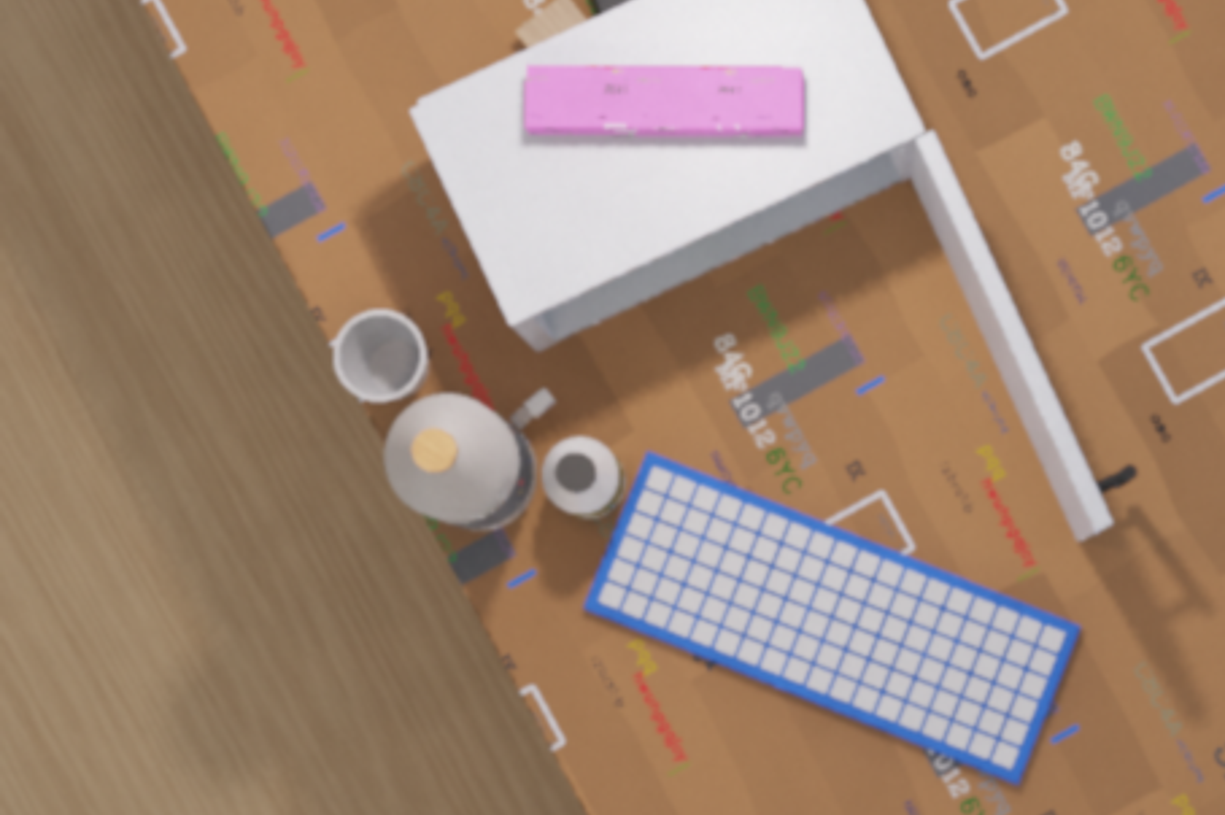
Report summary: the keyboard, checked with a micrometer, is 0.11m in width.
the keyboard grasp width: 0.11m
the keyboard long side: 0.31m
